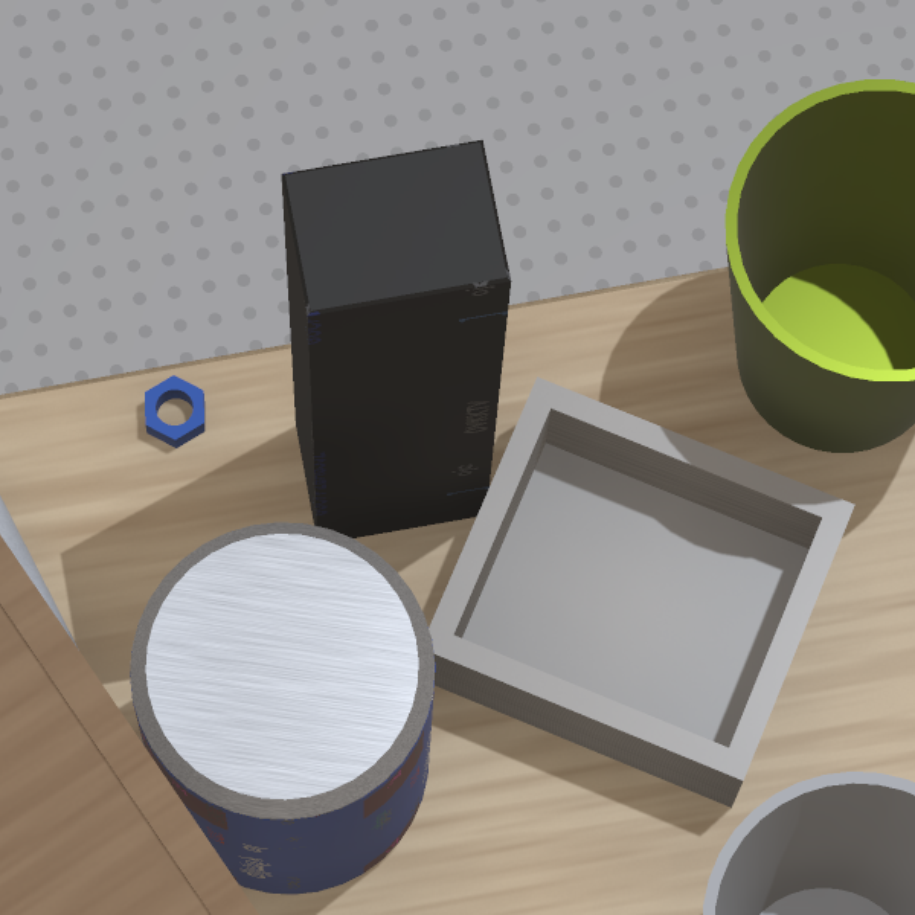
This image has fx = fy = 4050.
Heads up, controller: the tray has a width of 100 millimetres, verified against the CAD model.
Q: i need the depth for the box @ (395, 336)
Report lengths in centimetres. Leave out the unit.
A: 103.5
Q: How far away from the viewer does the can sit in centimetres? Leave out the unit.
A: 107.9
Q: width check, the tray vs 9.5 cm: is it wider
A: Yes
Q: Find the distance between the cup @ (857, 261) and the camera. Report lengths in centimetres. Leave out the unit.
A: 123.5
